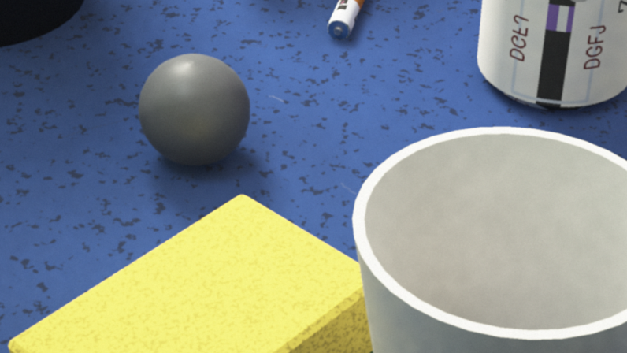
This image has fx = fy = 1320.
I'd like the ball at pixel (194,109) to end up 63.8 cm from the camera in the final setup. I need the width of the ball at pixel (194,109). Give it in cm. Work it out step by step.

Depth ≈ 49.7 cm
Opposite edges: (154, 70), (234, 149)
Apparent size = √((234 - 154)² + (149 - 70)²) = 112 px
Real size = depth × apparent size / focal length = 49.7 × 112 / 1320 = 4.2 cm
